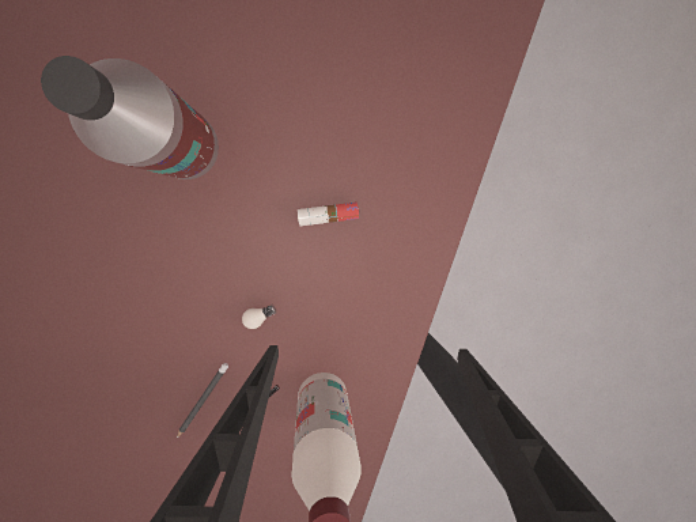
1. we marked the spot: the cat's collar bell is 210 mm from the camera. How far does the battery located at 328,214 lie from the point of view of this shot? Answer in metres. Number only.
0.343
